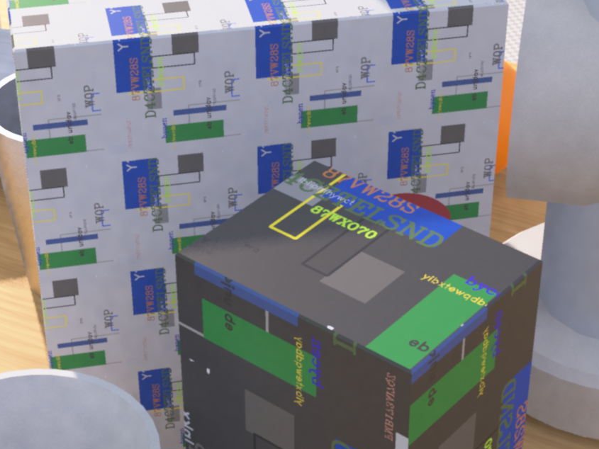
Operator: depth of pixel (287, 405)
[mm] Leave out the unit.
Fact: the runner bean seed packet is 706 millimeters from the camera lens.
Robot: 508
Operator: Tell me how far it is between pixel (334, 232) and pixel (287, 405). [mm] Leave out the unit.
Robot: 57
